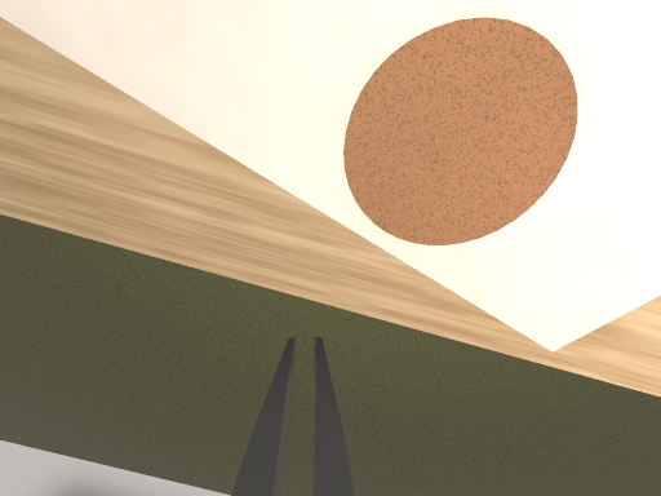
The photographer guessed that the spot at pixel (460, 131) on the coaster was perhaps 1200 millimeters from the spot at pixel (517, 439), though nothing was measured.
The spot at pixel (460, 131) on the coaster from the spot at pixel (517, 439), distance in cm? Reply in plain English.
My estimate is 256 cm.
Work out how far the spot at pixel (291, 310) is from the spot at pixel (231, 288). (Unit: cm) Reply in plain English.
The distance is about 32.1 cm.
